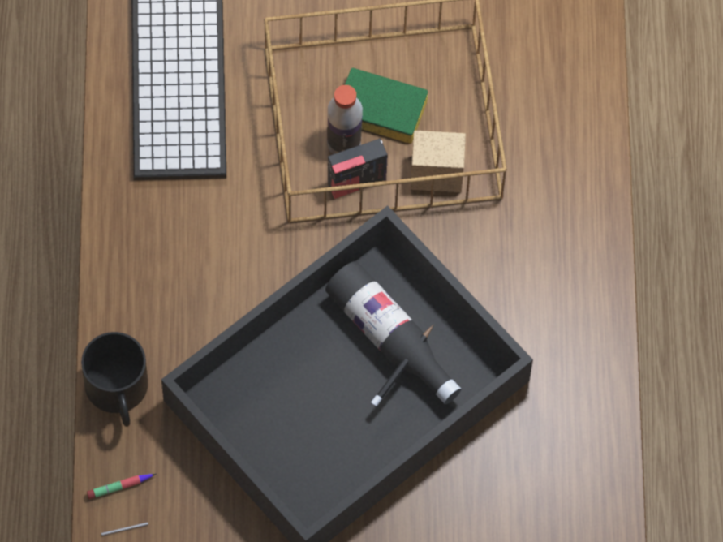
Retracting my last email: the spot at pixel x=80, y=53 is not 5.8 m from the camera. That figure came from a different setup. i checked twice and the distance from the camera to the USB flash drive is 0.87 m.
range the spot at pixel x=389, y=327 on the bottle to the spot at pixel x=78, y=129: 1.23 m.
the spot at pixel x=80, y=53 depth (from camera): 5.85 m.
